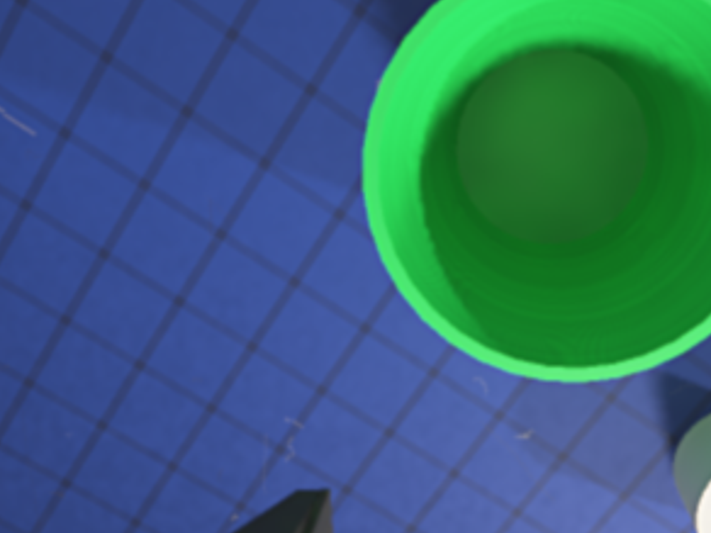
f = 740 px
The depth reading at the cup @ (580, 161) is 21.8 cm.
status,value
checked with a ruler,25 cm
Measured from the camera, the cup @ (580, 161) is 25 cm away.
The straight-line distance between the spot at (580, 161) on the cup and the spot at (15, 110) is 19.7 cm.
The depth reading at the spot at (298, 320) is 28.7 cm.
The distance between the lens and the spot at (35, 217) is 29.5 cm.
